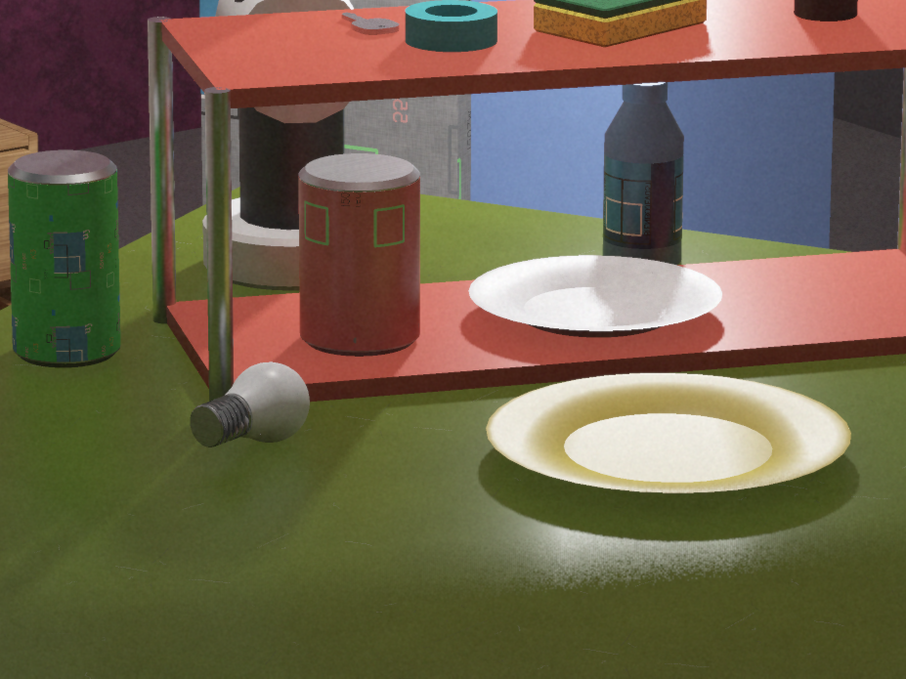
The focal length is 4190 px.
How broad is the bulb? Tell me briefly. roughly 0.04 m
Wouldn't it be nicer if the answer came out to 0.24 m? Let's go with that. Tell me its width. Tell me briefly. 0.04 m or so.
